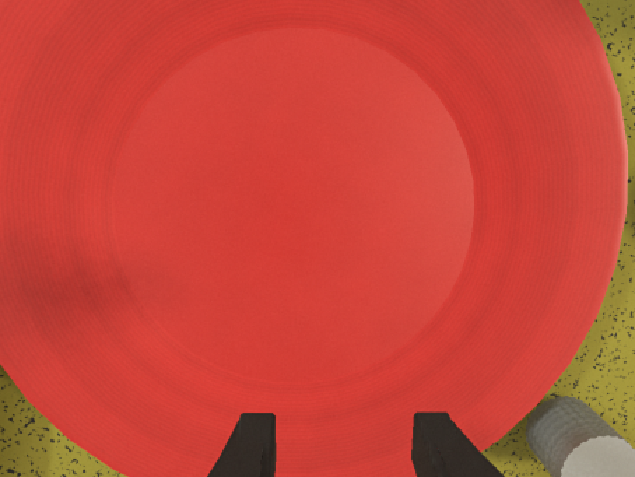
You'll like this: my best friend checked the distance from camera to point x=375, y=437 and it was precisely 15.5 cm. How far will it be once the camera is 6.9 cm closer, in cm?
That comes to 8.6 cm.

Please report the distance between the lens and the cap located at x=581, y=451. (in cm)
14.8 cm.

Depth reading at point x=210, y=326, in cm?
The depth is 14.9 cm.

